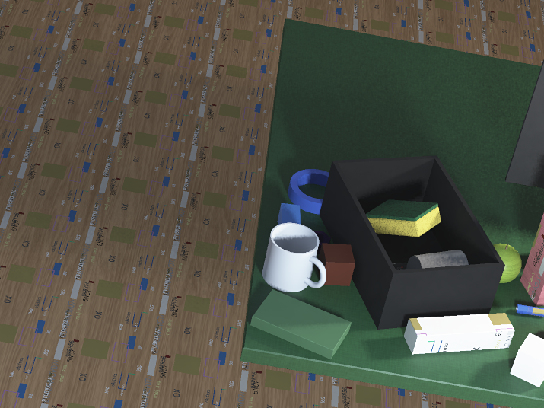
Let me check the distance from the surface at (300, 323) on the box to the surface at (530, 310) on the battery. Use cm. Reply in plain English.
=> Looks like 41 cm.
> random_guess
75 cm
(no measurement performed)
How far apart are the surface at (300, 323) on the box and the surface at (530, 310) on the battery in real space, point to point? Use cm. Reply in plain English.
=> Approximately 41 cm.
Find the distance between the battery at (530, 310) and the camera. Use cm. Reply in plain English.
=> Close to 262 cm.
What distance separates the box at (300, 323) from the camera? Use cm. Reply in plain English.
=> About 248 cm from the camera.
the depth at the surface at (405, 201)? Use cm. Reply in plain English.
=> Looks like 269 cm.
